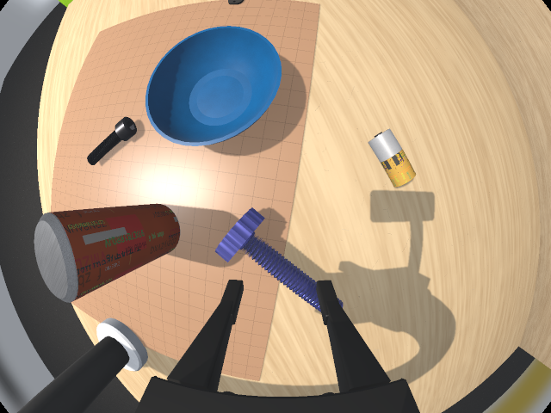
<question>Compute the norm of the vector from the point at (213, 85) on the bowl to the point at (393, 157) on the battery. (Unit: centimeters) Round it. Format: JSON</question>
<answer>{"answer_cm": 19}</answer>
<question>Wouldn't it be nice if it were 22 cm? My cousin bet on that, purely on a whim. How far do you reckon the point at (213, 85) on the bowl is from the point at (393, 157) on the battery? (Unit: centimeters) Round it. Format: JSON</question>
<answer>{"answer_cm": 19}</answer>
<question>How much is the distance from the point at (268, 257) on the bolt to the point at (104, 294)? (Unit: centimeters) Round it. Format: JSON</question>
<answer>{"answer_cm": 25}</answer>
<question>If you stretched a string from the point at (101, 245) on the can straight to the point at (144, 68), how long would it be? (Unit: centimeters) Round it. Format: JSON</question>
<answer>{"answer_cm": 23}</answer>
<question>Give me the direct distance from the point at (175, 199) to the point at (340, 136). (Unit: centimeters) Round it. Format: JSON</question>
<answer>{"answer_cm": 17}</answer>
